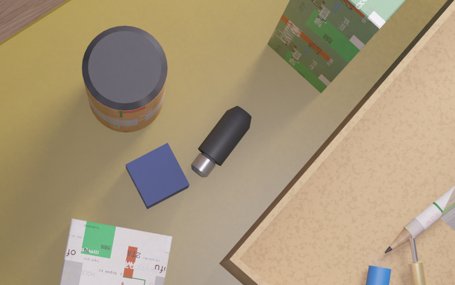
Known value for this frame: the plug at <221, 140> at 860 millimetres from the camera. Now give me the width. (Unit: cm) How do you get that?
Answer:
Depth = 86.0 cm (given)
Edge pixels: (209, 133), (232, 150)
Span in the image = sqrt((232 - 209)^2 + (150 - 133)^2) = 29 px
Focal length: about 1510 px
True span = depth * span in the image / focal length = 86.0 * 29 / 1510 = 1.7 cm
